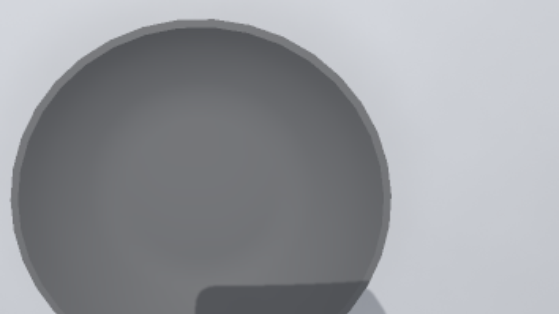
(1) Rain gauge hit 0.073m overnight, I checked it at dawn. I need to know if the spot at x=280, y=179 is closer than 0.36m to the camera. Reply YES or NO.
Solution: YES.
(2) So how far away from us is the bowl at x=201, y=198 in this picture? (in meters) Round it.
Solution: 0.28
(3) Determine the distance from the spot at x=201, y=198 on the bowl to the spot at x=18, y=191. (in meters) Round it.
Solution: 0.08
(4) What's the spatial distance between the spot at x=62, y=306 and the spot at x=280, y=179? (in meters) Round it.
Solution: 0.11
